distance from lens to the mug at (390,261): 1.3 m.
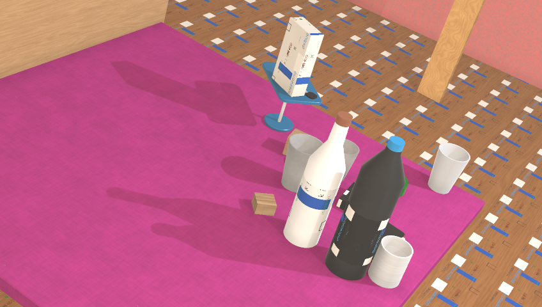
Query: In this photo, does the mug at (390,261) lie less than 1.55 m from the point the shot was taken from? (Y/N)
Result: Y
